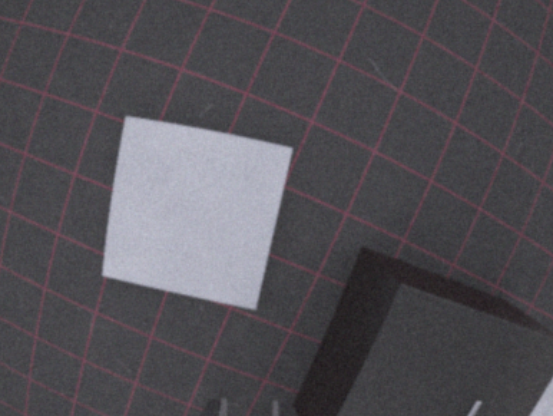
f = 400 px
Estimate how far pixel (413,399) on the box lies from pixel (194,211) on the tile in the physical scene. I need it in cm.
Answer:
15.9 centimetres
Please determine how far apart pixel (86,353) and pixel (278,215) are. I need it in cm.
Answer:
16.7 centimetres
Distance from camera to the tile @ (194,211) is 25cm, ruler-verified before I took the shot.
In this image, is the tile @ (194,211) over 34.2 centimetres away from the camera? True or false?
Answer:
False
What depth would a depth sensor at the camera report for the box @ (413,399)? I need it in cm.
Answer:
19.2 centimetres
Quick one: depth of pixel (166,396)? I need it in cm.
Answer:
27.6 centimetres
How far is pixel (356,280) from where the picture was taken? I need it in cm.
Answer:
25 centimetres
